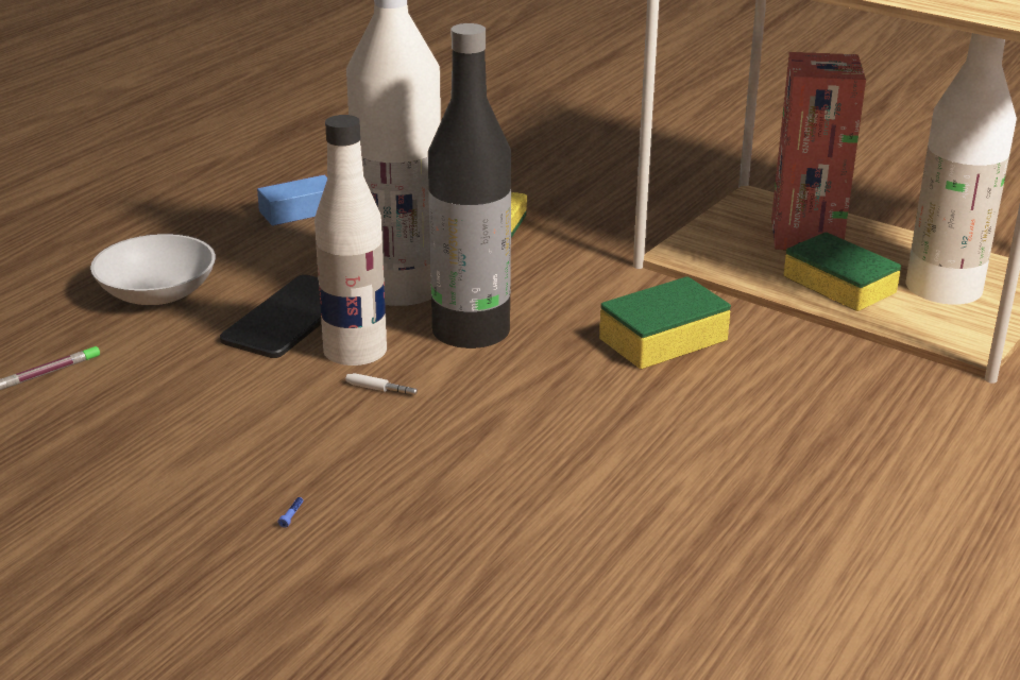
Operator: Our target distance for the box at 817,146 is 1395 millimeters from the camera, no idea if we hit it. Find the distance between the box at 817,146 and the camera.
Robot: Approx. 1491 millimeters
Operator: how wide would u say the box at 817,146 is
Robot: Approx. 78 millimeters
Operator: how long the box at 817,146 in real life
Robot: Approx. 191 millimeters
